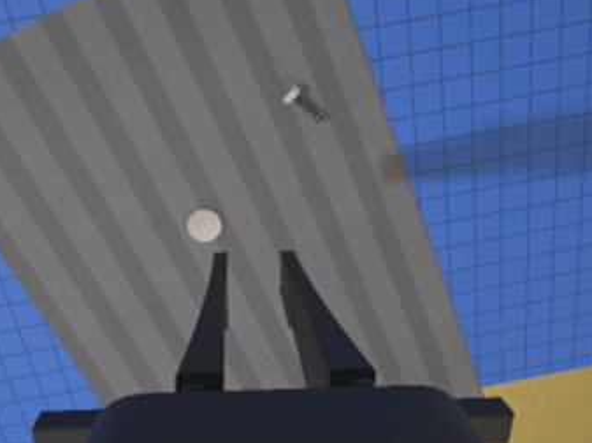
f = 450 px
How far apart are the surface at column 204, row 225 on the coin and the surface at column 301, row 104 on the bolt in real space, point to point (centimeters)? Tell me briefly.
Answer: approx 9.7 centimetres
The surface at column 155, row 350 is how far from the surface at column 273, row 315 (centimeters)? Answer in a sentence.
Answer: They're about 8.7 centimetres apart.
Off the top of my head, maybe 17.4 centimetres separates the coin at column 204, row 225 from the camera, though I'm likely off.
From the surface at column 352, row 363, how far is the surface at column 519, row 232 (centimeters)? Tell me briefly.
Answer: Roughly 27.1 centimetres in a straight line.
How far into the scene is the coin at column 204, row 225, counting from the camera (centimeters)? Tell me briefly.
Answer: Approximately 28.6 centimetres.
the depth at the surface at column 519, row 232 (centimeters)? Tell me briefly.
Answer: 33.1 centimetres from the camera.
